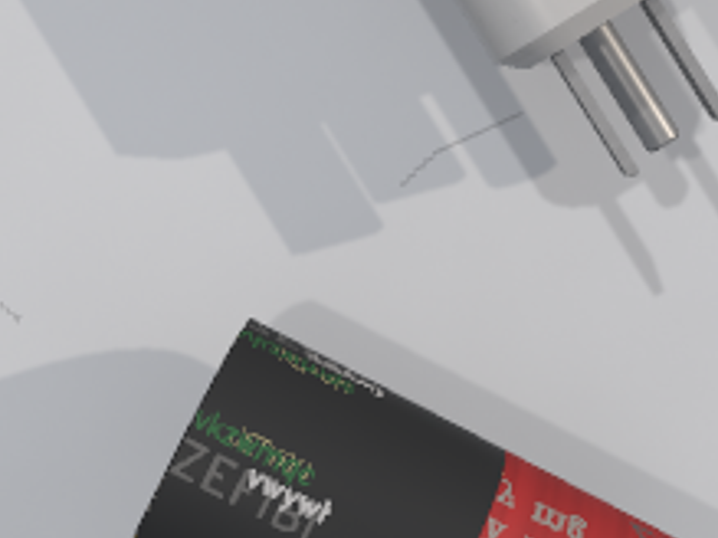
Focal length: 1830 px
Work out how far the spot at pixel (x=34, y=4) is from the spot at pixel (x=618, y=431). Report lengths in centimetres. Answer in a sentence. The 3D distance between the spot at pixel (x=34, y=4) and the spot at pixel (x=618, y=431) comes to 9.7 cm.
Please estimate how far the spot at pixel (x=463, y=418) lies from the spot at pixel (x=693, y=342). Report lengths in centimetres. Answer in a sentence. Going straight from the spot at pixel (x=463, y=418) to the spot at pixel (x=693, y=342) covers 3.2 cm.
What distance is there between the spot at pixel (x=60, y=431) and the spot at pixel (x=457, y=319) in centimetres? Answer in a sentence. Taking depth into account, the spot at pixel (x=60, y=431) and the spot at pixel (x=457, y=319) are 5.6 cm apart.
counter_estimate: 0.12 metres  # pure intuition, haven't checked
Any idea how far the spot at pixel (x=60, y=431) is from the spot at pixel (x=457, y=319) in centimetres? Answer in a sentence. The segment joining the spot at pixel (x=60, y=431) and the spot at pixel (x=457, y=319) has a length of 5.6 cm.
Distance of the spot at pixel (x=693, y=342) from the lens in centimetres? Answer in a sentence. The spot at pixel (x=693, y=342) sits 24.5 cm from the camera.
